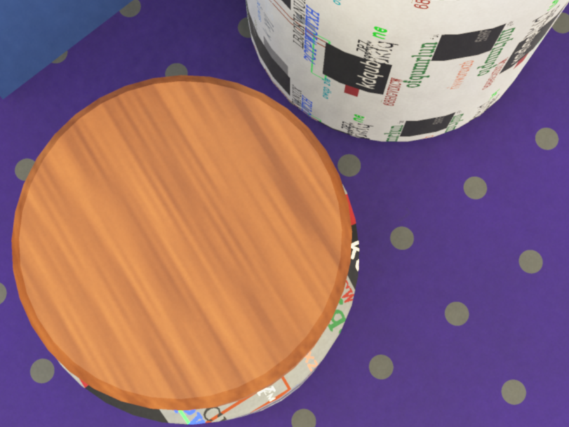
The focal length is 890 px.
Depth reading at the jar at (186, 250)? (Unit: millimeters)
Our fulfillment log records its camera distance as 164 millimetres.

164 millimetres

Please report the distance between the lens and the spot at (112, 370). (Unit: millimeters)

159 millimetres

